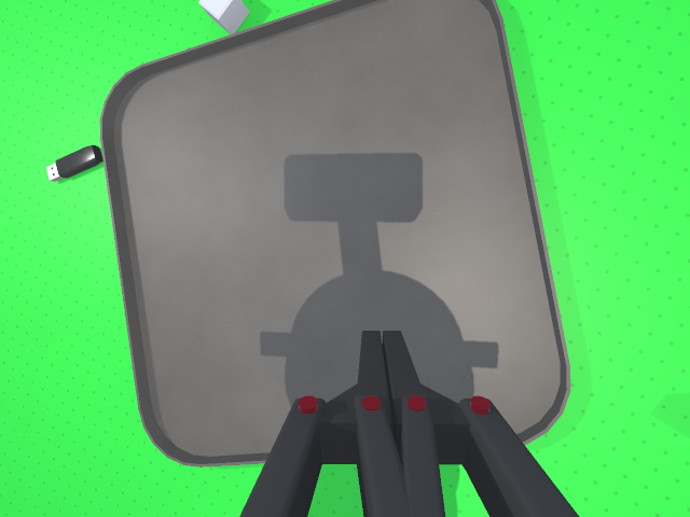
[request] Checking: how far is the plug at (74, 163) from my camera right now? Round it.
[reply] 29 cm
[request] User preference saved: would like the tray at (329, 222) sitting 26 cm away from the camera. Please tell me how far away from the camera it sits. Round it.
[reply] 25 cm
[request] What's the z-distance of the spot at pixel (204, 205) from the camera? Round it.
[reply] 28 cm
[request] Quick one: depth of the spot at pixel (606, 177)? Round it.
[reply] 22 cm
